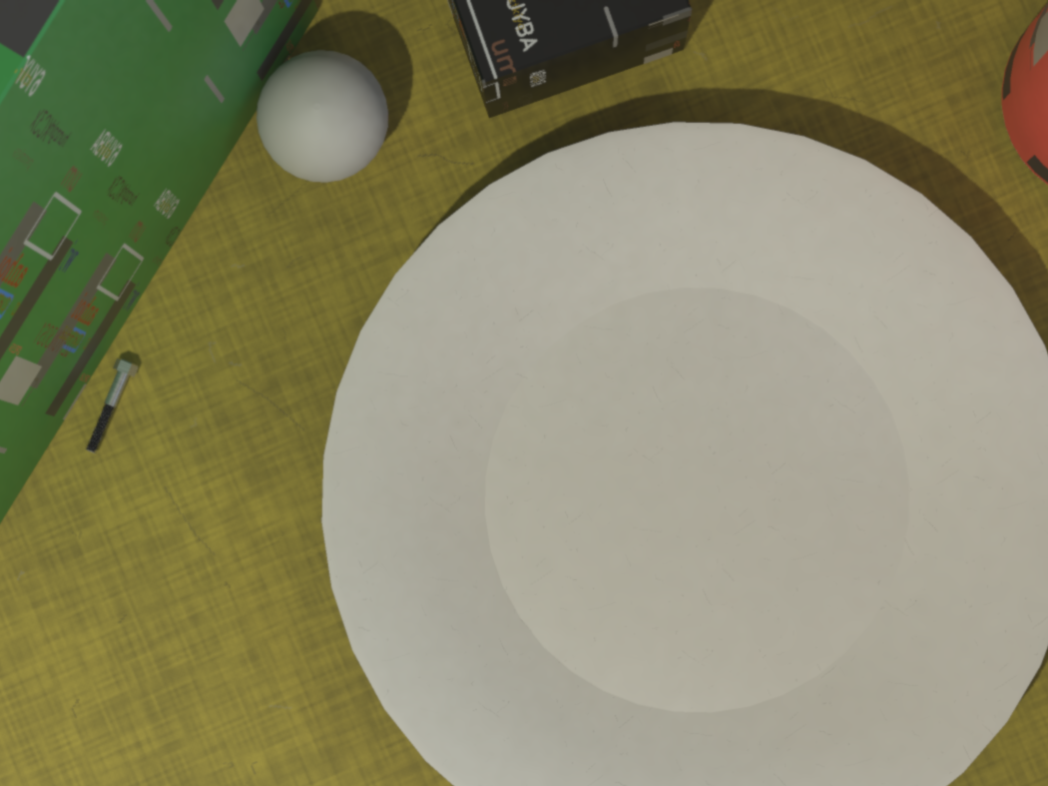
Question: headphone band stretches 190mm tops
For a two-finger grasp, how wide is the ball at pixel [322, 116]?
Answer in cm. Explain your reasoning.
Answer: Distance ≈ 94.9 cm
Opposite edges: (261, 140), (382, 92)
Span in the image = √((382 - 261)² + (140 - 92)²) = 130 px
Focal length ≈ 3160 px
True span = distance × span in the image / focal length = 94.9 × 130 / 3160 = 3.9 cm
